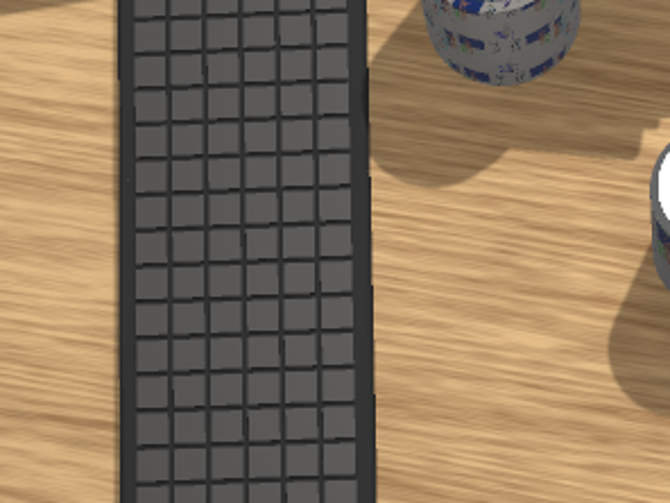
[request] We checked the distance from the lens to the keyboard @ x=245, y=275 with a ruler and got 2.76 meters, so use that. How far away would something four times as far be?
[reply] 11.04 meters
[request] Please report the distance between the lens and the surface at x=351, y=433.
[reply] 2.72 meters
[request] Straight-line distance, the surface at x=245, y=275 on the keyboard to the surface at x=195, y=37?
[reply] 0.17 meters
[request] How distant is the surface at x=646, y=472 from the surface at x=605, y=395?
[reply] 0.06 meters
